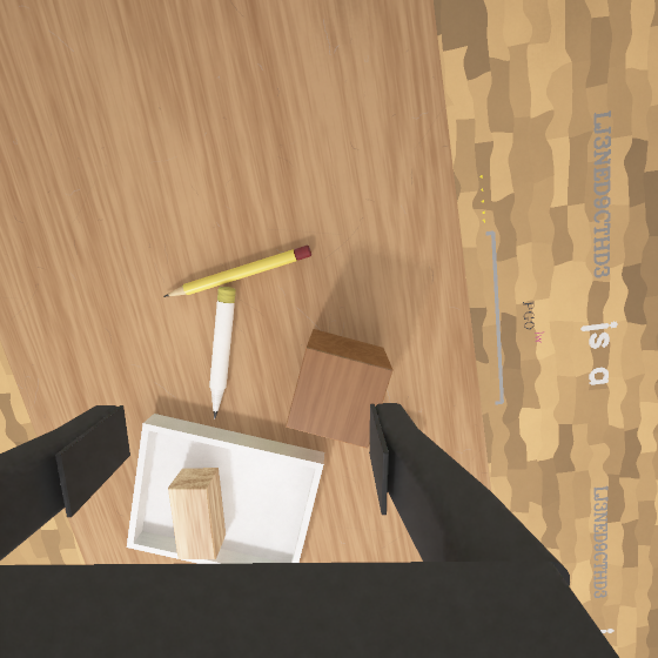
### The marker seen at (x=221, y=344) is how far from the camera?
It's 26.1cm away.

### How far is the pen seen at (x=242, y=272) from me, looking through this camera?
Somewhere near 25.3cm.

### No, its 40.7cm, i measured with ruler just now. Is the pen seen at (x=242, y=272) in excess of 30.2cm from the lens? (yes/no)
yes

